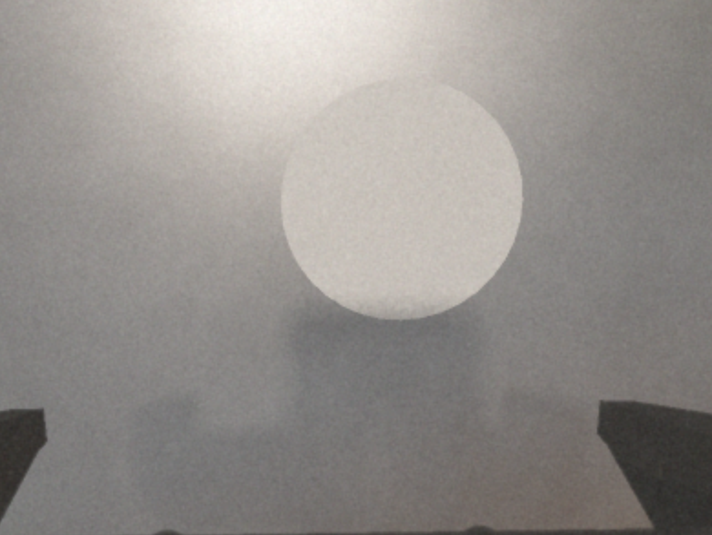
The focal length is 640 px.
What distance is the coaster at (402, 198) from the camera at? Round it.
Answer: 0.23 m.
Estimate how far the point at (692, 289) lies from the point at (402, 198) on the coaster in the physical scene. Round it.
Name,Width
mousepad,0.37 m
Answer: 0.12 m.
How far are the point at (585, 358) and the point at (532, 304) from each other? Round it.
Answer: 0.03 m.
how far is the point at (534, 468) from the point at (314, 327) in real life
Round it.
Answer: 0.11 m.
